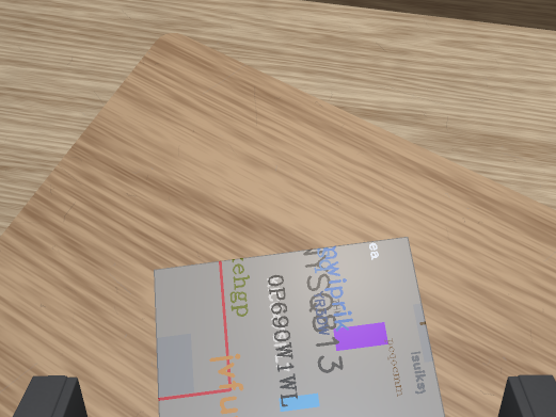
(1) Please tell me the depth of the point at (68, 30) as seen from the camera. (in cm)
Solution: 53.8
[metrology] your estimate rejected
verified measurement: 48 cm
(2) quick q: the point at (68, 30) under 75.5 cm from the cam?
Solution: Yes
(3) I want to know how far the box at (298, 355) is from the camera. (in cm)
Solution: 31.7
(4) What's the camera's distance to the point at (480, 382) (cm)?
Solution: 36.2
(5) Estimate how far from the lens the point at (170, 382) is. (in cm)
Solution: 31.6
